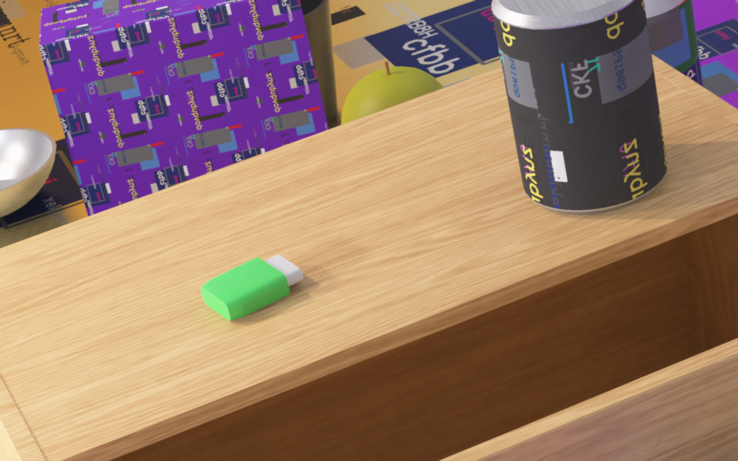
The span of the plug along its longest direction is 1.8 in.
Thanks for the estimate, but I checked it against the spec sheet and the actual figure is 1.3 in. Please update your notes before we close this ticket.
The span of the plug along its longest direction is 1.3 in.
